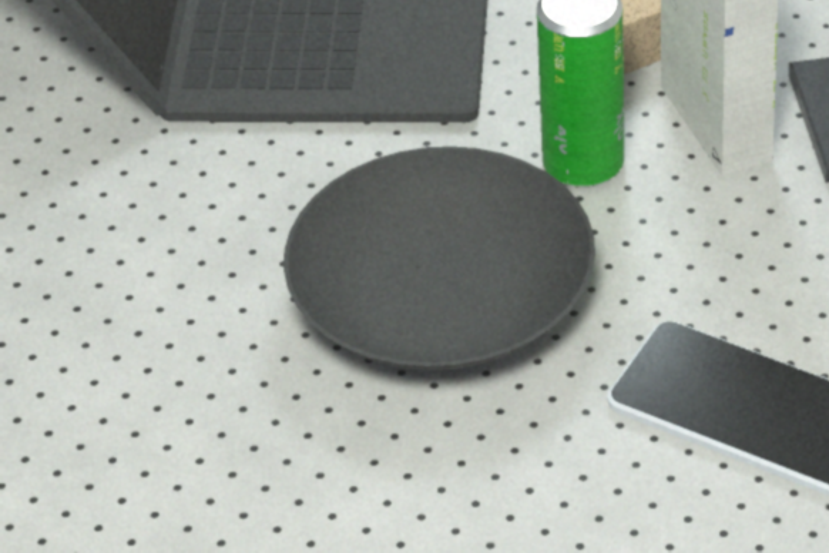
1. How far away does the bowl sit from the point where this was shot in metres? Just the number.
1.82
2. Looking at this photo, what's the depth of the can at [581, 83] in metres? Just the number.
1.81
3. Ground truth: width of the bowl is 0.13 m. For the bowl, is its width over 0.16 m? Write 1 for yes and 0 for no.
0
